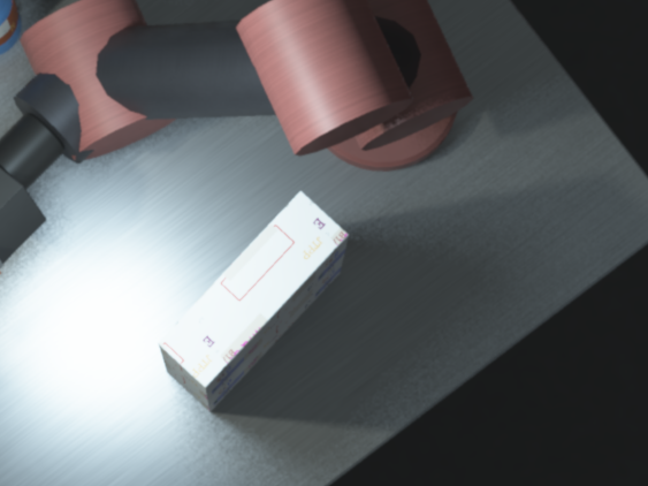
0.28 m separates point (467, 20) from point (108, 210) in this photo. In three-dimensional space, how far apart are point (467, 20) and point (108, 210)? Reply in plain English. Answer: 0.28 m
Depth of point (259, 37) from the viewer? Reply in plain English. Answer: The depth is 2 m.
